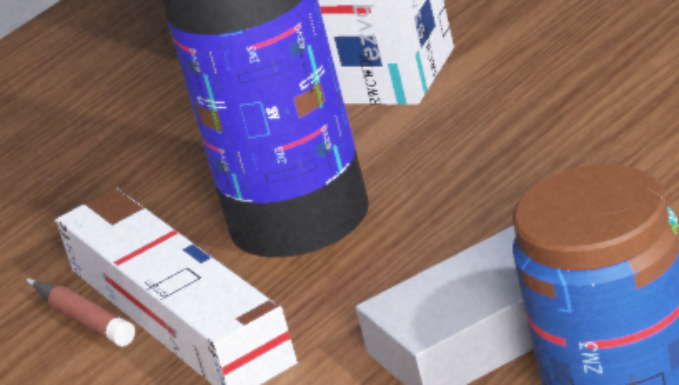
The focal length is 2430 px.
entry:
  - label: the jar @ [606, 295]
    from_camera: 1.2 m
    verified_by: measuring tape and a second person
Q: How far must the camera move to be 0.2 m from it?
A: That would be 1 m.
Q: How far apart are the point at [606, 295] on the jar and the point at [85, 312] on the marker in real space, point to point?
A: Taking depth into account, the point at [606, 295] on the jar and the point at [85, 312] on the marker are 0.36 m apart.
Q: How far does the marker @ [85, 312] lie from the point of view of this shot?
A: The distance from the camera to the marker @ [85, 312] is 1.43 m.
